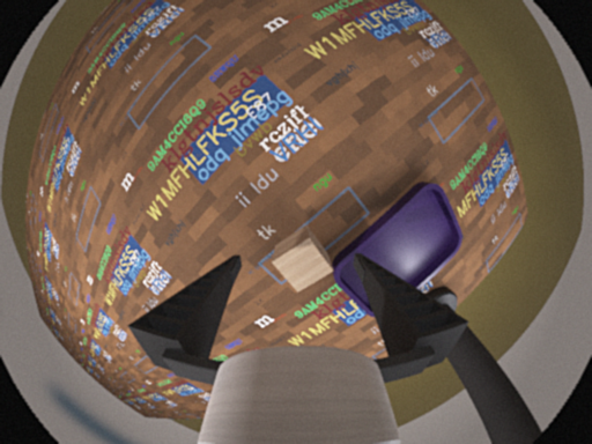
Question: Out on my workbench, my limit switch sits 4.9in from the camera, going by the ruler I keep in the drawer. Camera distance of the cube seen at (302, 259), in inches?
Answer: It's about 7.2in away.

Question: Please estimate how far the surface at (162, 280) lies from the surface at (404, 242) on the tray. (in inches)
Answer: roughly 13in

